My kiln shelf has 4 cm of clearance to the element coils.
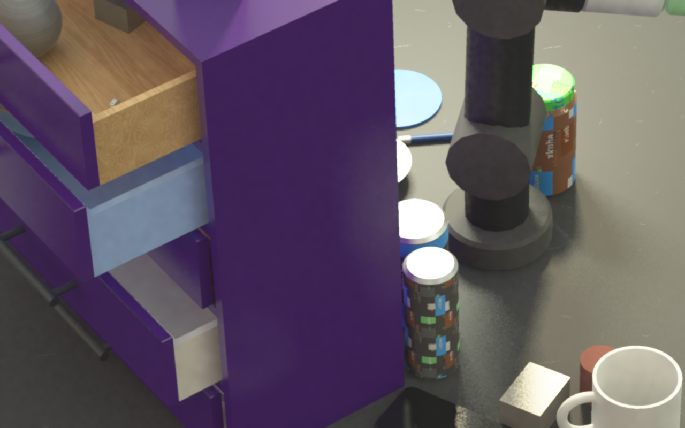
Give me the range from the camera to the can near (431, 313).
The can near (431, 313) sits about 293 cm away.
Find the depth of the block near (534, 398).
It's roughly 292 cm from the lens.
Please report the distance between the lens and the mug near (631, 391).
Roughly 294 cm.
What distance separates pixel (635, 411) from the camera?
285 cm or so.
